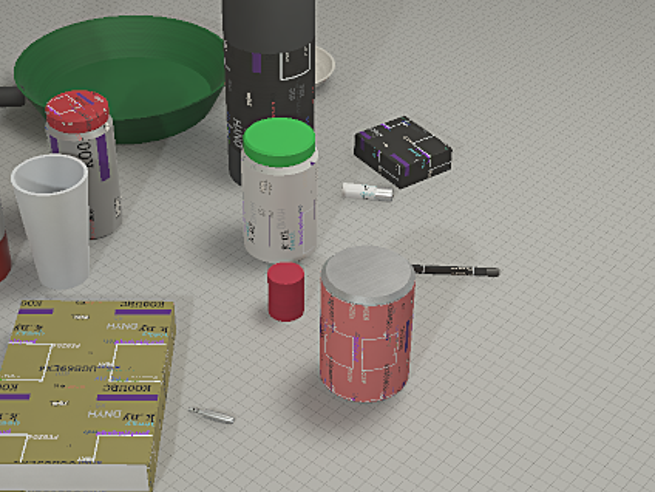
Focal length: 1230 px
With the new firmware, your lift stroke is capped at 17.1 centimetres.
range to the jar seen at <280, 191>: 108.2 centimetres
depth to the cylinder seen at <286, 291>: 105.2 centimetres
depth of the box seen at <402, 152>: 124.7 centimetres
